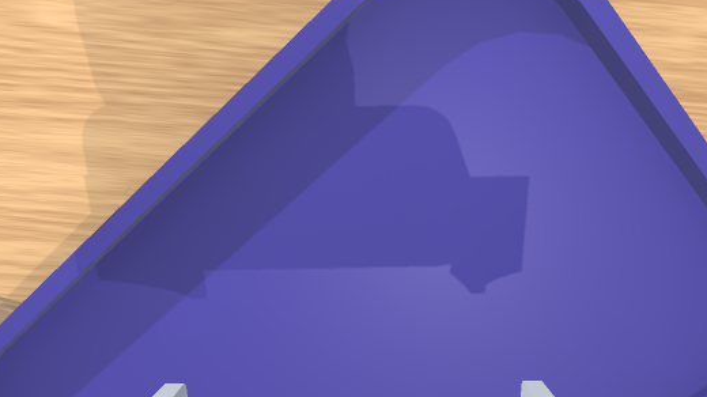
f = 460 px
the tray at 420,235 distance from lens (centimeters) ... 17.8
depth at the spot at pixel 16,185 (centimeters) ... 18.5
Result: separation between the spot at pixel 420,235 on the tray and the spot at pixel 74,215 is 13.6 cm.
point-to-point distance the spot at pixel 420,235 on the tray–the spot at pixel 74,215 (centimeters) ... 13.6
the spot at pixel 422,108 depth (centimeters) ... 16.3
